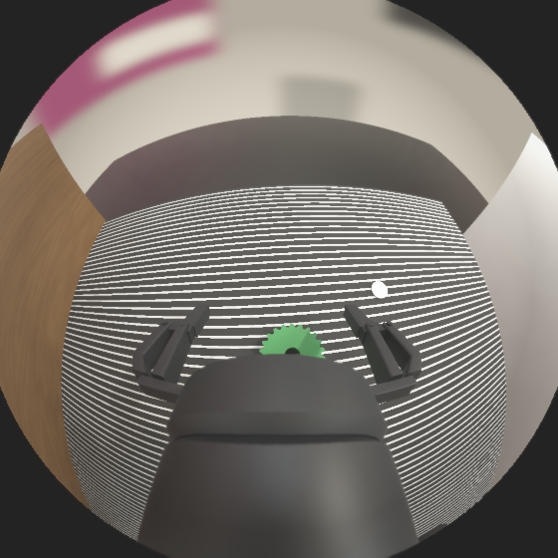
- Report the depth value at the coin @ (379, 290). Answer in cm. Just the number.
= 18.7
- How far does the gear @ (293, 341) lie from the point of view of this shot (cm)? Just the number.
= 15.8
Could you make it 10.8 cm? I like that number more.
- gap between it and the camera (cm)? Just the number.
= 15.8
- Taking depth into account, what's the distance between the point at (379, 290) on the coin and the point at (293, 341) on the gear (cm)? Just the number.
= 11.2
